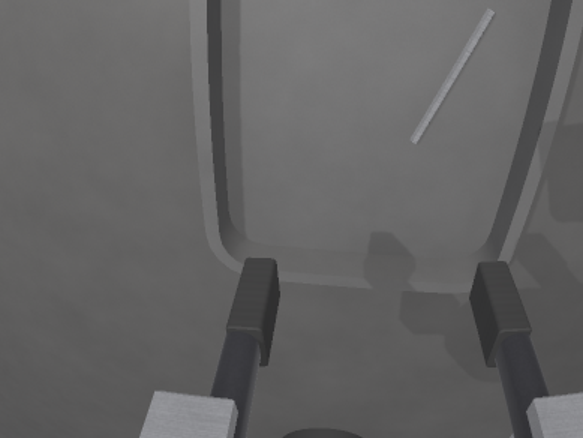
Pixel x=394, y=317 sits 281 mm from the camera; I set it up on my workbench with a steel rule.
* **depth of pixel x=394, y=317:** 281 mm.
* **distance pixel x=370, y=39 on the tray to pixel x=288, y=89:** 44 mm.
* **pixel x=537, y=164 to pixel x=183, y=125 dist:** 173 mm.
